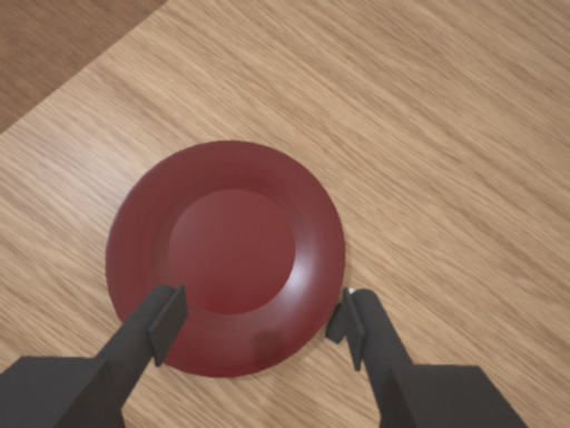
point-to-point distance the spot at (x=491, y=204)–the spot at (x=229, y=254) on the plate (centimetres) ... 26
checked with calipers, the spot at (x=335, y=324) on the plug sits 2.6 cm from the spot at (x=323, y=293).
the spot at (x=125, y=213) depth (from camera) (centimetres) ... 19.4
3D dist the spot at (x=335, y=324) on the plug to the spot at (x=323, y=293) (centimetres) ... 2.6
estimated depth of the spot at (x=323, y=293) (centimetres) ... 20.4
